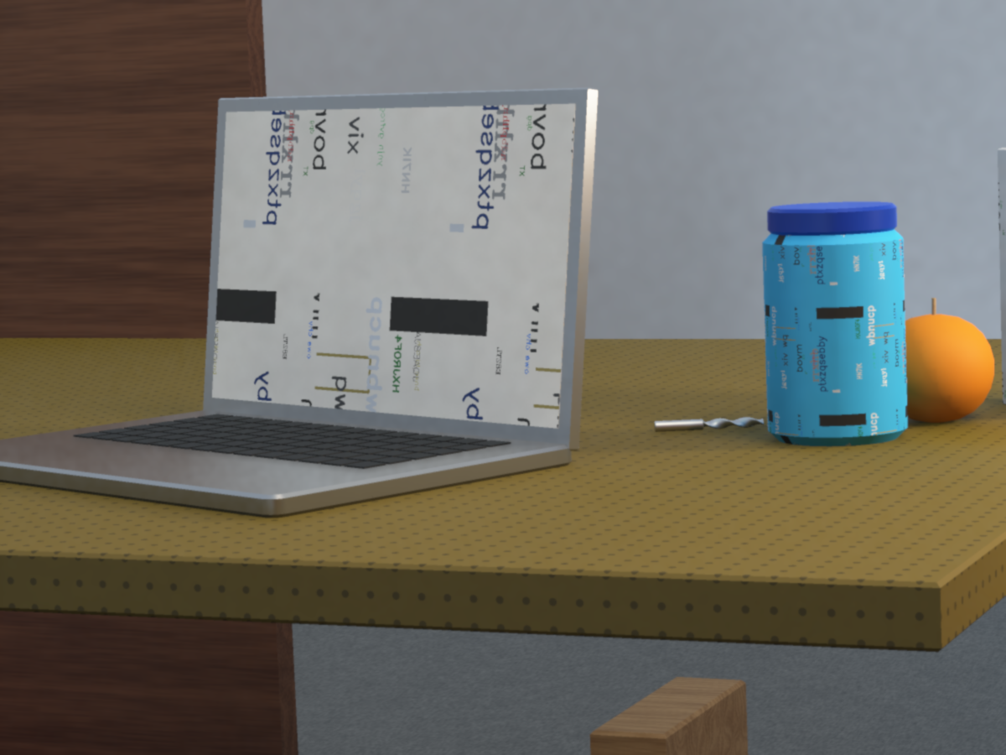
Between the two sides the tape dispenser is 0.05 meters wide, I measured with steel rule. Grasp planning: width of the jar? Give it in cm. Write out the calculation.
Depth ≈ 164.2 cm
Opposite edges: (765, 326), (905, 322)
Size in the image = √((905 − 765)² + (326 − 322)²) = 140 px
Focal length ≈ 2860 px
True size = depth × size in the image ÷ focal length = 164.2 × 140 ÷ 2860 = 8.0 cm
